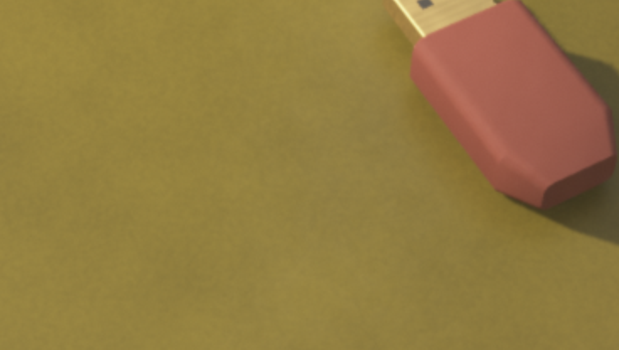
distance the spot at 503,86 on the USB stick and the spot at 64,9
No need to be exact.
Roughly 6 cm.
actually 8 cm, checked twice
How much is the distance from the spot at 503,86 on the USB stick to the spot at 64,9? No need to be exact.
8 cm.
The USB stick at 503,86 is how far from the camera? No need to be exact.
Roughly 30 cm.
